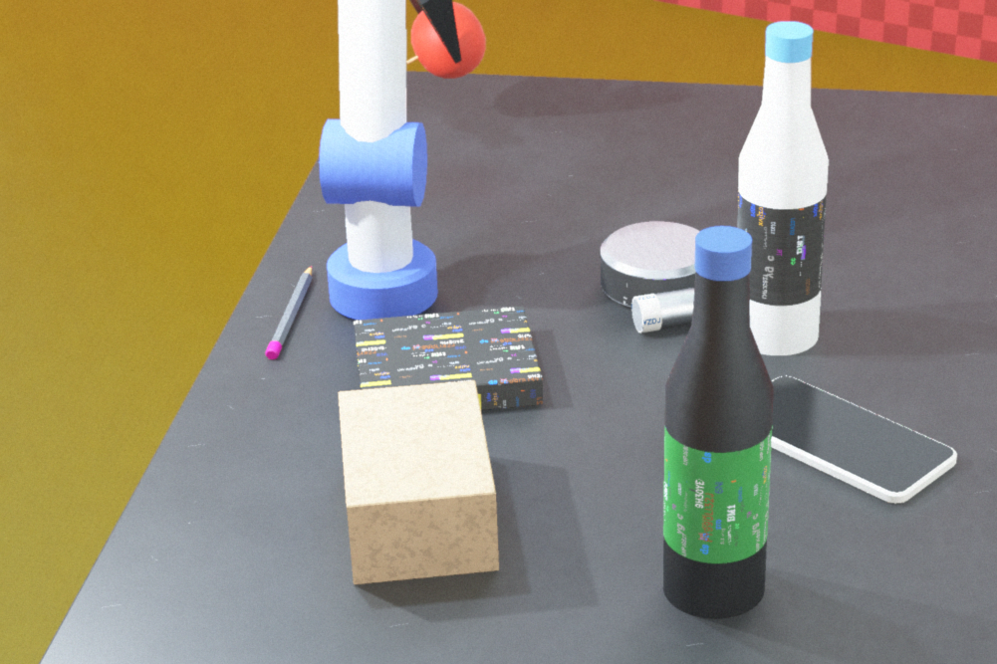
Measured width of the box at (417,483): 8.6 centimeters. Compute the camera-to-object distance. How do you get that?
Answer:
Actual size ≈ 8.6 cm (as stated)
Endpoints: (346, 488), (492, 475)
Apparent size = √((492 - 346)² + (488 - 475)²) = 147 px
Focal length ≈ 2000 px
Depth = focal length × actual size / apparent size = 2000 × 8.6 / 147 = 117.0 cm
